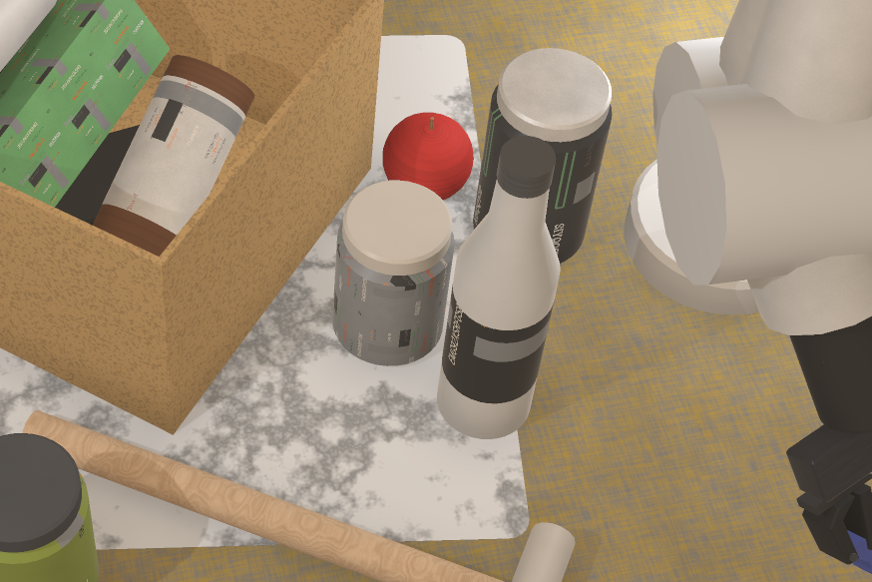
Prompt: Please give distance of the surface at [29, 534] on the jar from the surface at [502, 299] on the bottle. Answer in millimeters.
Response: 293 mm.

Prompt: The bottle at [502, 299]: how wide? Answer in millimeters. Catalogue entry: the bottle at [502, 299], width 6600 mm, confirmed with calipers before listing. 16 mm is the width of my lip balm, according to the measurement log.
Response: That 6600 mm doesn't fit this picture. I'd estimate 58 mm.

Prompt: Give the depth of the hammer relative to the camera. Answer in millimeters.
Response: 1047 mm.

